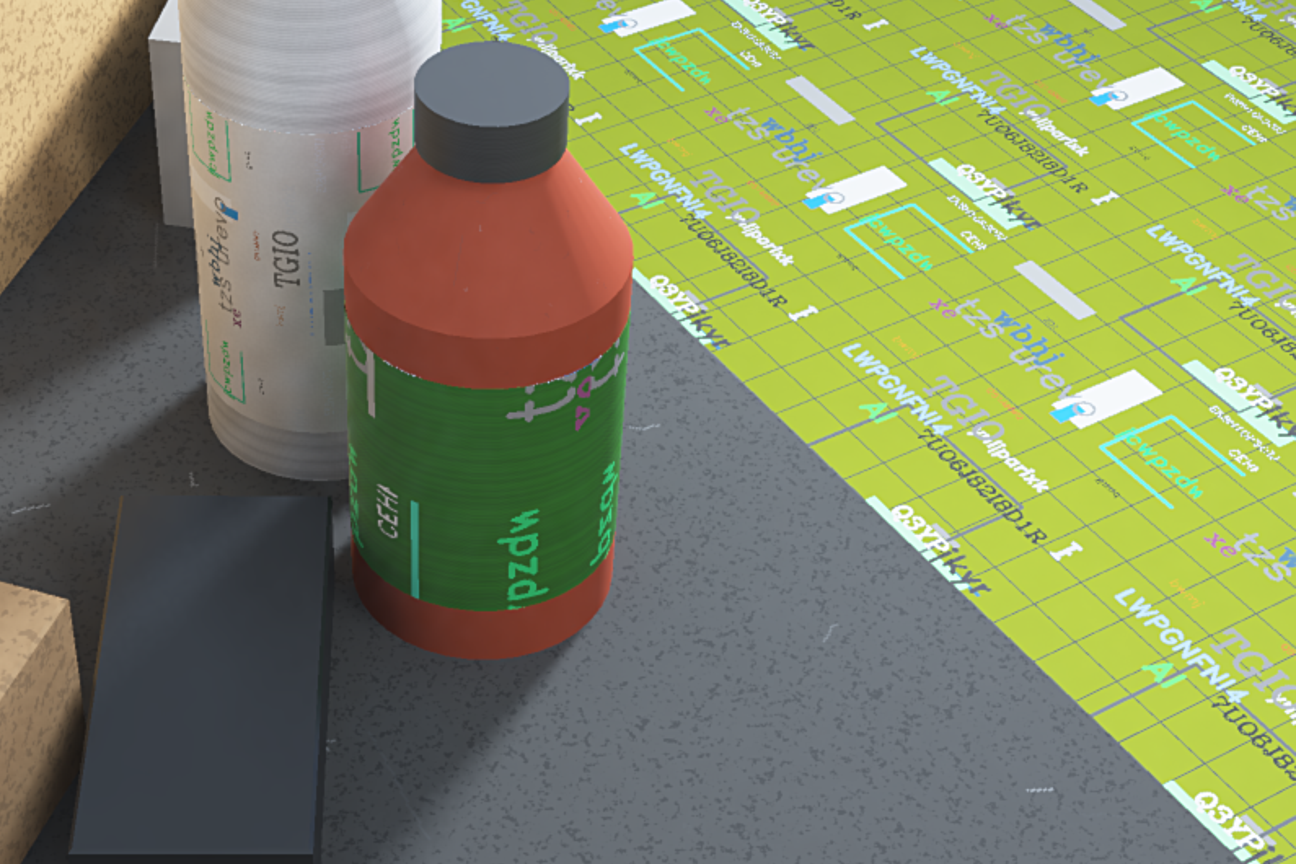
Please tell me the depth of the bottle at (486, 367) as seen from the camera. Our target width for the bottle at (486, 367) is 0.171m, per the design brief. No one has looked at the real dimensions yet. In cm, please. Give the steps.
Real size ≈ 5.7 cm
Endpoints: (346, 350), (626, 350)
Size in the image = 626 - 346 = 280 px
Focal length ≈ 2500 px
Distance from the camera = focal length * real size / size in the image = 2500 * 5.7 / 280 = 50.9 cm
